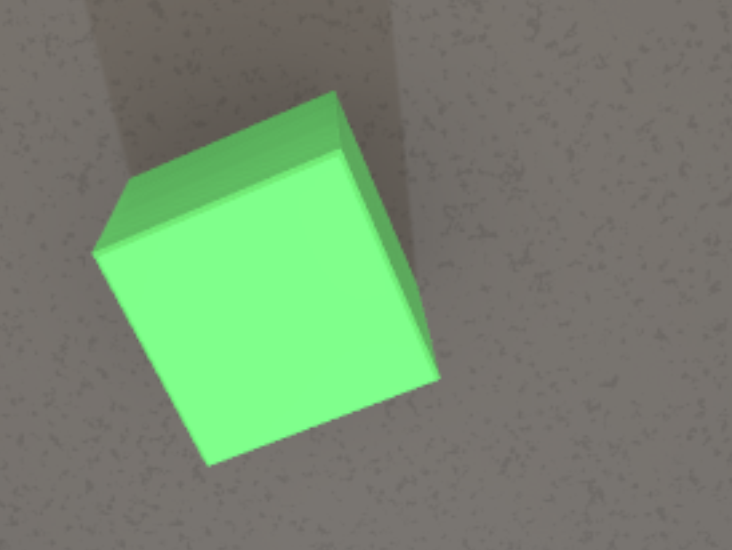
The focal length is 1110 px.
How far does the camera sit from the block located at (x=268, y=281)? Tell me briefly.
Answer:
7.5 inches.
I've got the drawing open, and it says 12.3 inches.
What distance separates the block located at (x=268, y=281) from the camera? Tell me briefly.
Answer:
12.3 inches from the camera.
